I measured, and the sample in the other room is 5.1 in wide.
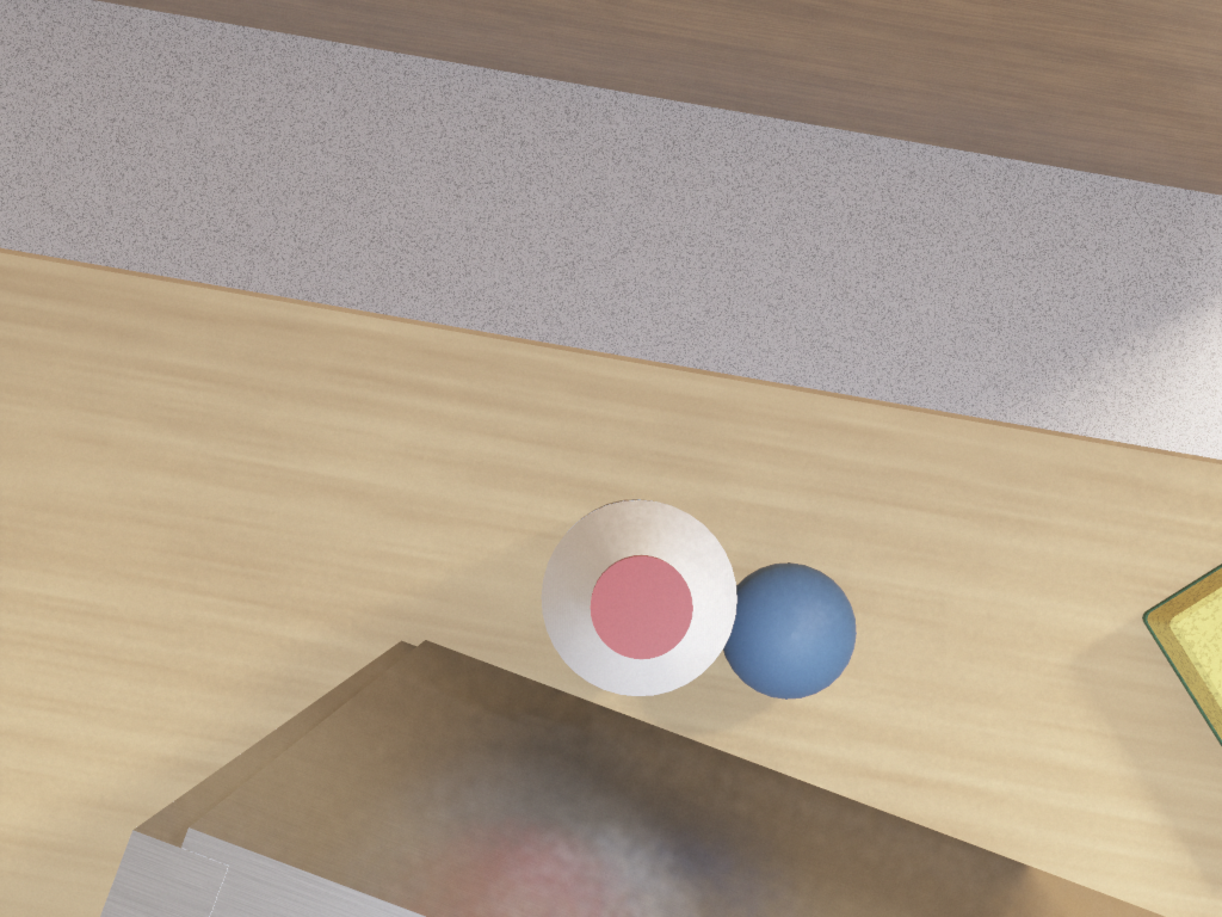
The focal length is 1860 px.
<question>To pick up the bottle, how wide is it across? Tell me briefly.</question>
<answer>The bottle has a width of 2.4 in.</answer>
